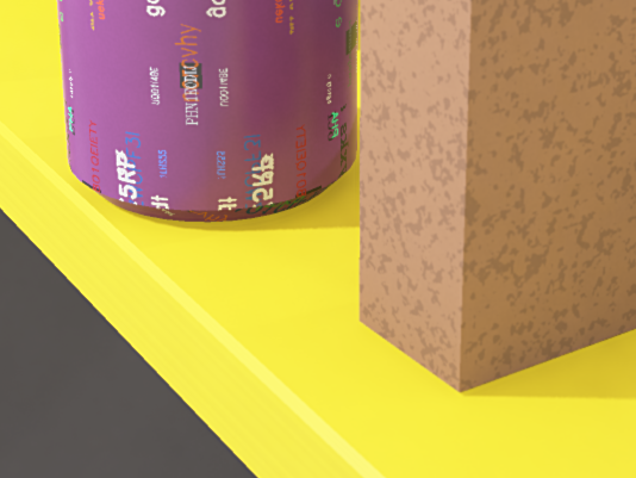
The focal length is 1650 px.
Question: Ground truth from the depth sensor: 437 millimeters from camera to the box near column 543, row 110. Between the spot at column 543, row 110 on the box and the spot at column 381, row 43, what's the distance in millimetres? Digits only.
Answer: 48

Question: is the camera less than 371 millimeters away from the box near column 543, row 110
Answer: No

